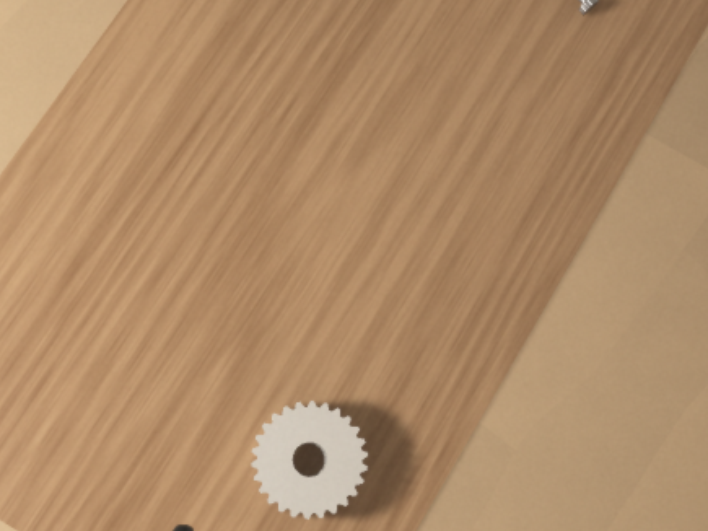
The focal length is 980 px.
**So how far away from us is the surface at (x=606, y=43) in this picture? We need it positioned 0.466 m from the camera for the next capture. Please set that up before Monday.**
around 0.467 m

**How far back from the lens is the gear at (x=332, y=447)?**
around 0.401 m

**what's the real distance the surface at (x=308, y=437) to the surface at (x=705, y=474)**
around 0.179 m

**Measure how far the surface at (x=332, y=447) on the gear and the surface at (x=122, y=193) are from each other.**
around 0.144 m

